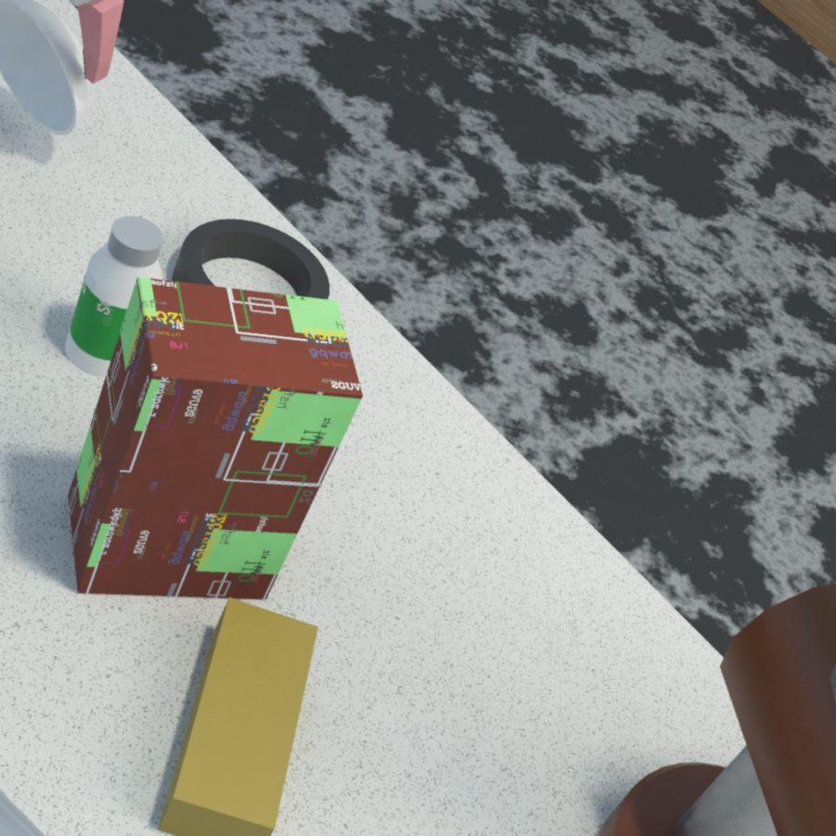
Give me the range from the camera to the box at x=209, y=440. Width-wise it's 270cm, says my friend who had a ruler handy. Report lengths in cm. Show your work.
270cm can't be right, so I'll go by the picture.
Actual span ≈ 12.4 cm
Edges: (95, 411), (321, 483)
Span in the image = √((321 - 95)² + (483 - 411)²) = 237 px
Focal length ≈ 1560 px
Depth = focal length · actual span / span in the image = 1560 · 12.4 / 237 = 81.6 cm
